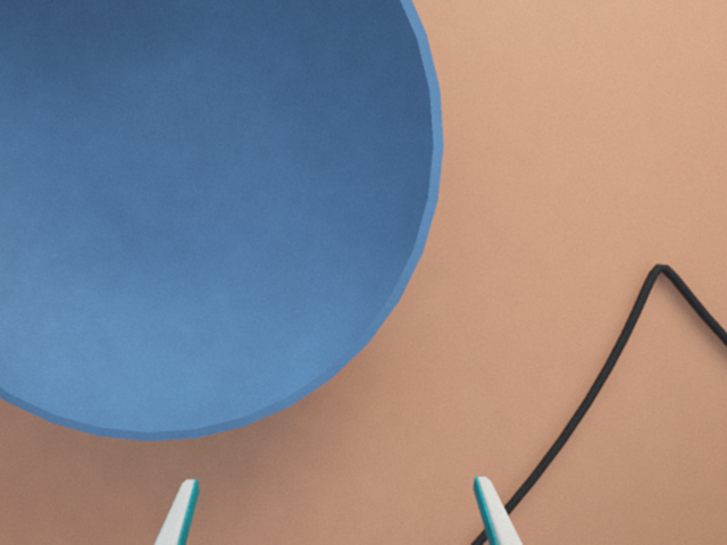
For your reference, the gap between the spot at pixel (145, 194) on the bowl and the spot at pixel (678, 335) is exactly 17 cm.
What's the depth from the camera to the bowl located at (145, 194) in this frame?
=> Depth: 15.3 cm.
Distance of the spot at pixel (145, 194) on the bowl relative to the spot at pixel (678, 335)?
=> Straight line: 17 cm.
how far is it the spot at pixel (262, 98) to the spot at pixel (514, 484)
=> Straight line: 14.5 cm.
